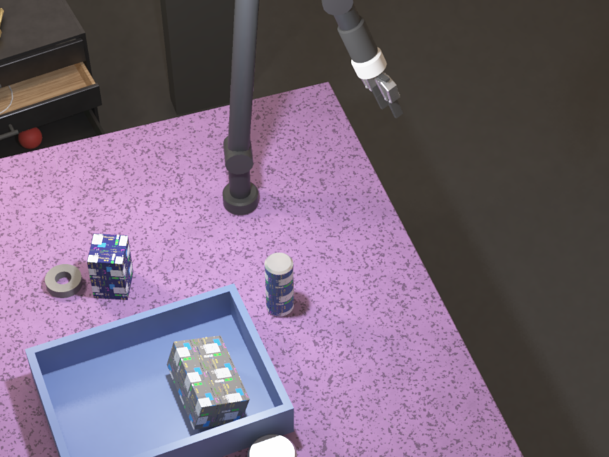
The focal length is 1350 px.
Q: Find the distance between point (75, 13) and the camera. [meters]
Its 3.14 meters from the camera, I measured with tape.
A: 3.14 meters
